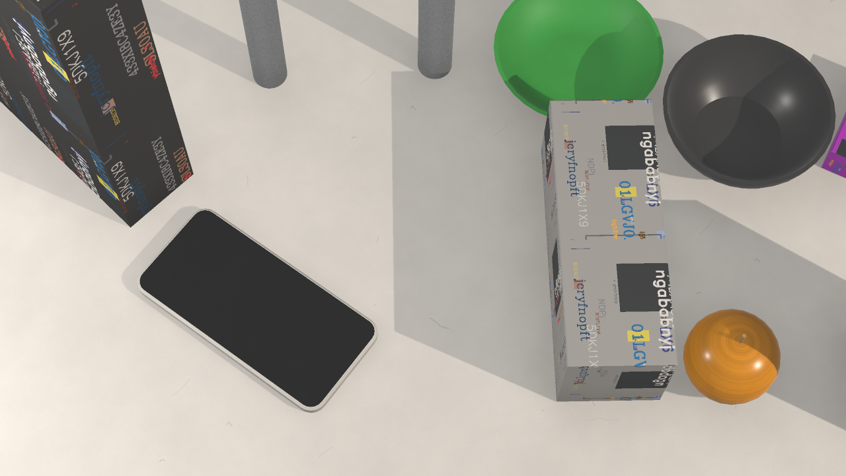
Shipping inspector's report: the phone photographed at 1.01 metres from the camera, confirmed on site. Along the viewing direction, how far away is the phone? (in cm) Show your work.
Distance from the camera ≈ 101.0 cm (given)
Answer: 101.0 cm
